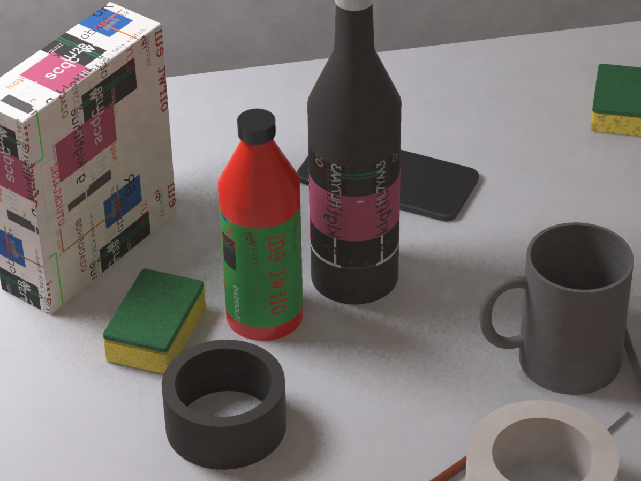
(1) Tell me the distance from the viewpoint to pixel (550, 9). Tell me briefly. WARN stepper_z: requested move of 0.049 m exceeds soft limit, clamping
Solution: Close to 2.28 m.
